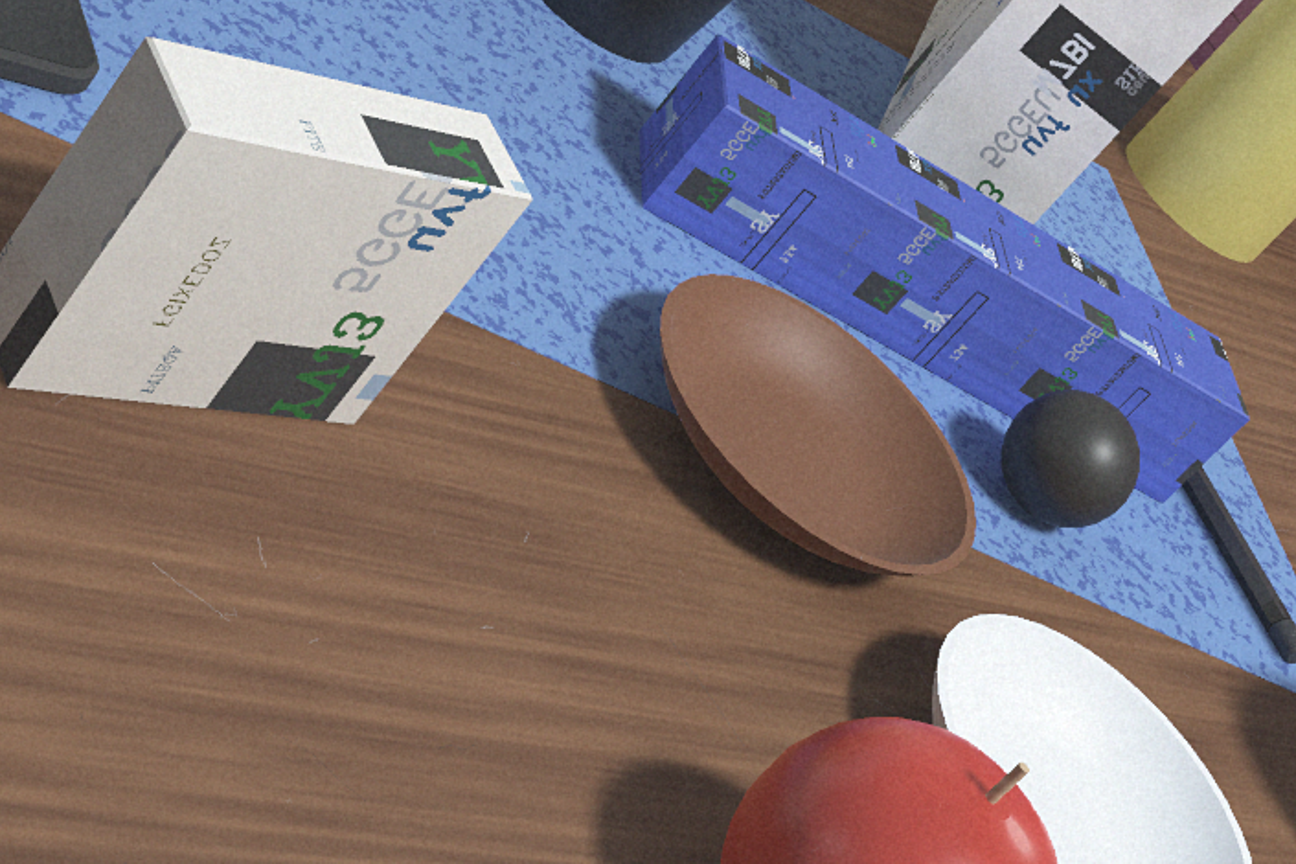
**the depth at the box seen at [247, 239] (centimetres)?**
~47.7 centimeters

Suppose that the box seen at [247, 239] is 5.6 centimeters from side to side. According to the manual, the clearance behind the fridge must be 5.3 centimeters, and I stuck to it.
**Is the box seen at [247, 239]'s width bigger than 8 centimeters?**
no

